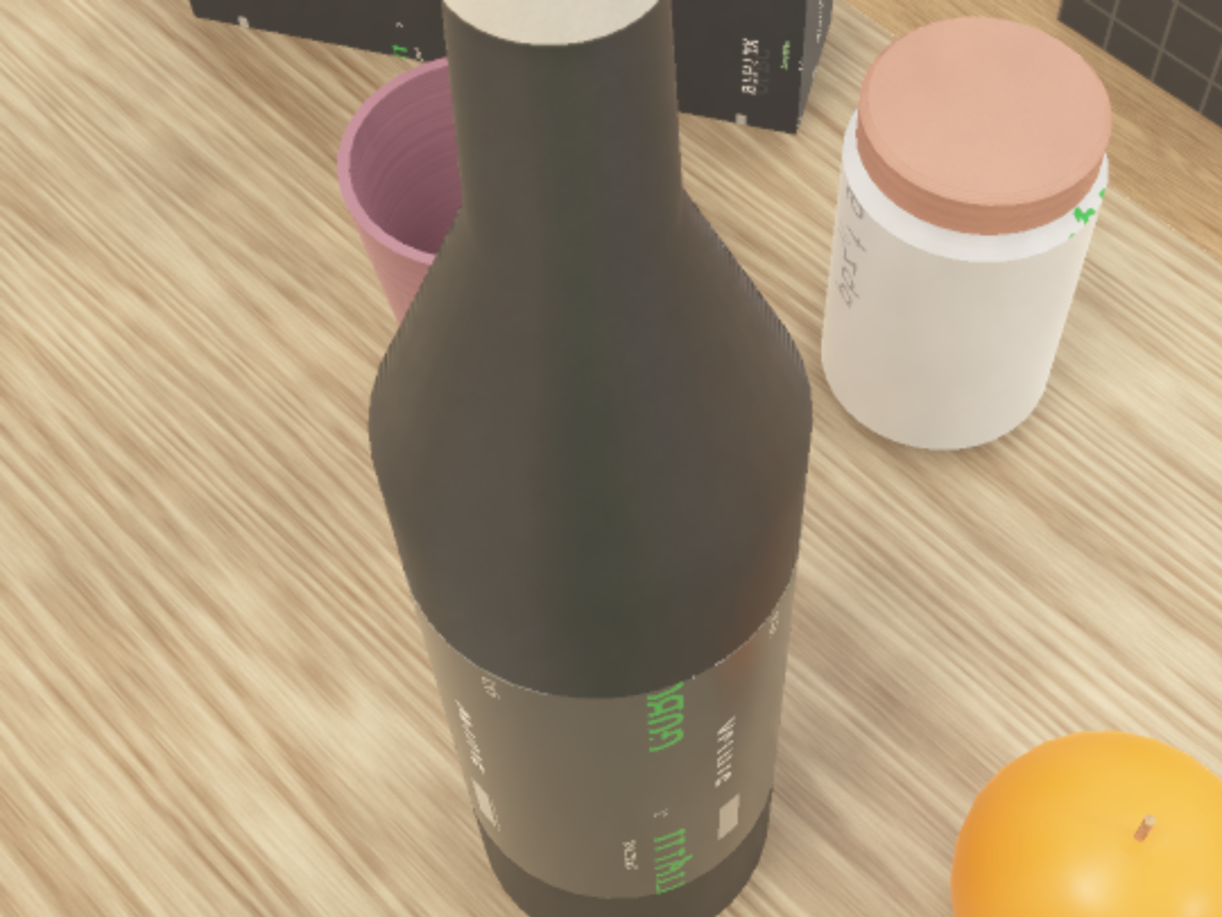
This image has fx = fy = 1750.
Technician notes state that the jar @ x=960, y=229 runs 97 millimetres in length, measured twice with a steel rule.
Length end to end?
97 millimetres

